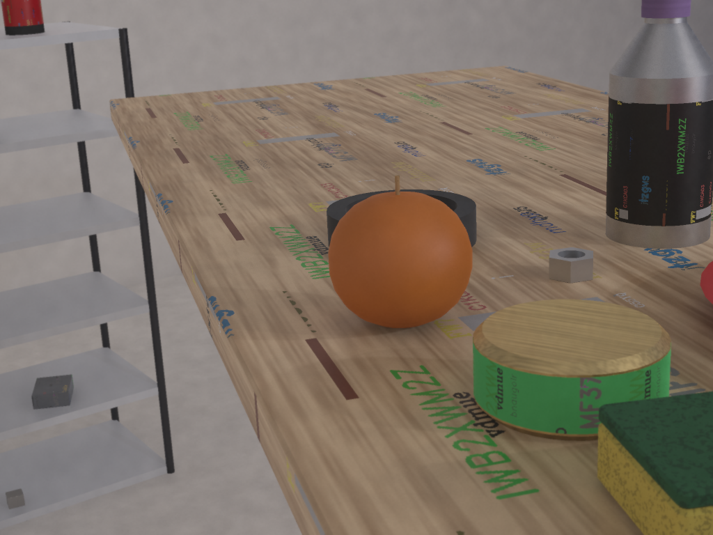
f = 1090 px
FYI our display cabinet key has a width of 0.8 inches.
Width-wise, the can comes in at 3.2 inches.
